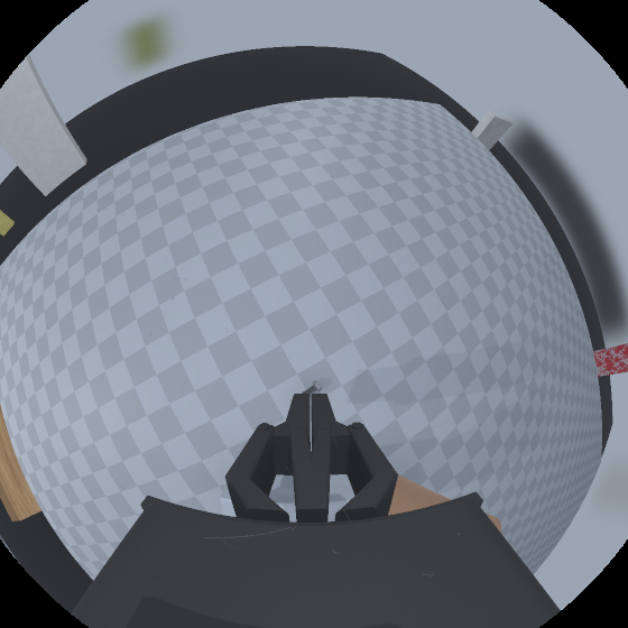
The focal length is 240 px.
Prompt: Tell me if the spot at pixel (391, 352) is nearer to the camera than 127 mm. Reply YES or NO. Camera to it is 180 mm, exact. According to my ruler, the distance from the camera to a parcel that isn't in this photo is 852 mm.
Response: NO.

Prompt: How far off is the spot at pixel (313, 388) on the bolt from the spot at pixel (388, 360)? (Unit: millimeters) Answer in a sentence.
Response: Going straight from the spot at pixel (313, 388) on the bolt to the spot at pixel (388, 360) covers 63 mm.

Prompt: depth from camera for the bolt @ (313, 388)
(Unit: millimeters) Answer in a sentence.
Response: The camera is separated from the bolt @ (313, 388) by 159 mm.

